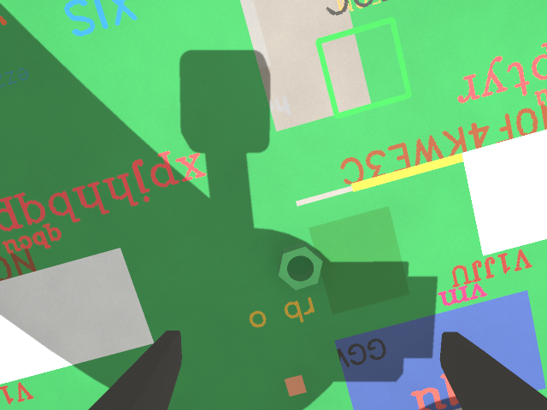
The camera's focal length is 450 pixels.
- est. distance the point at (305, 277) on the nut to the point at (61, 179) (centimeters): 10.6
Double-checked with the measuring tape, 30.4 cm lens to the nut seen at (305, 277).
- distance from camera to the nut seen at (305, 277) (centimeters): 30.4
